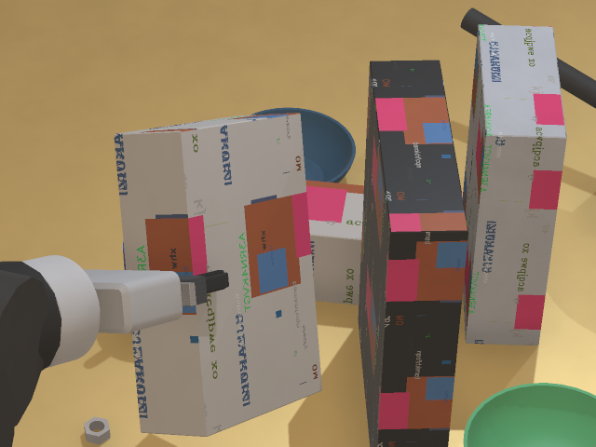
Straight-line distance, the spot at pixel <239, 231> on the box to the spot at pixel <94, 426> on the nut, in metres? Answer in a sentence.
The straight-line distance between the spot at pixel <239, 231> on the box and the spot at pixel <94, 426> on the nut is 0.27 metres.
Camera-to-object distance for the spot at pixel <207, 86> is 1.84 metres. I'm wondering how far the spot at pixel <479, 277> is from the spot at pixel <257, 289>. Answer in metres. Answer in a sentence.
The straight-line distance between the spot at pixel <257, 289> and the spot at pixel <479, 277> is 0.26 metres.
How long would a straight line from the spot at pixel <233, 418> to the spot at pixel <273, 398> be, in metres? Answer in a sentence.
The distance from the spot at pixel <233, 418> to the spot at pixel <273, 398> is 0.05 metres.
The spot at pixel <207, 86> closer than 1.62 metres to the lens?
Nope
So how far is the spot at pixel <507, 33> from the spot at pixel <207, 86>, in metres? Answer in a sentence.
As the crow flies, the spot at pixel <507, 33> to the spot at pixel <207, 86> is 0.41 metres.
